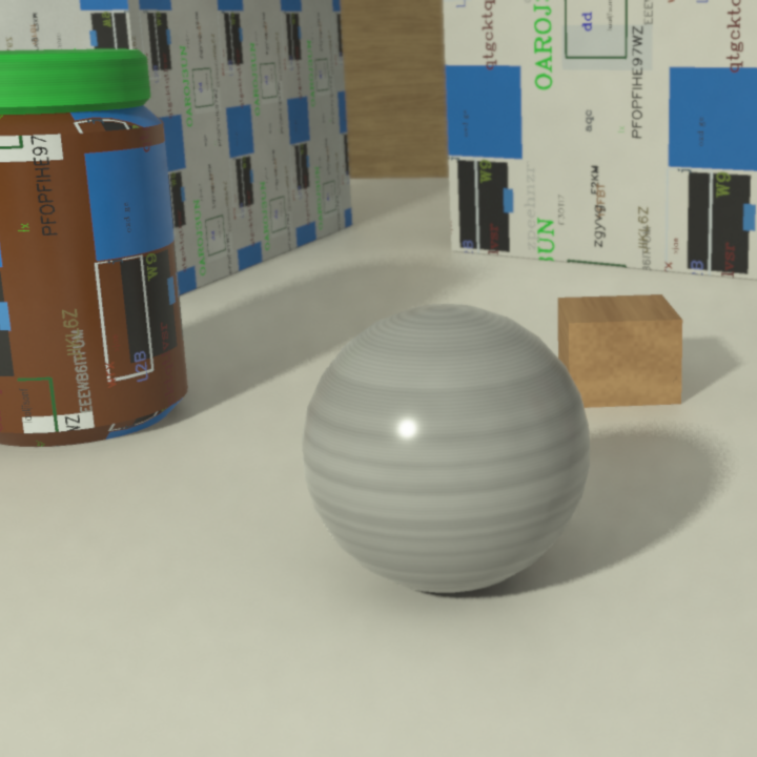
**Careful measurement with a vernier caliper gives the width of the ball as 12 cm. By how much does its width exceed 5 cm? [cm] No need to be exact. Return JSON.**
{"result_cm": 7}

